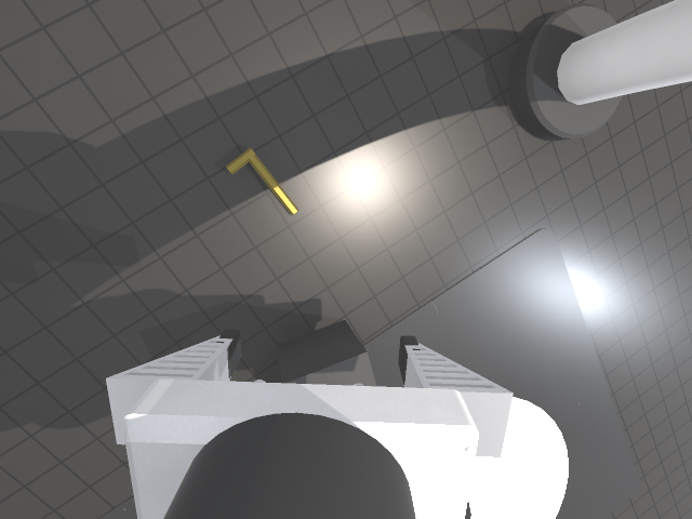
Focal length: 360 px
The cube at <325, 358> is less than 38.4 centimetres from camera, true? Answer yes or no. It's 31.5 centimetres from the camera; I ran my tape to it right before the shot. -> yes
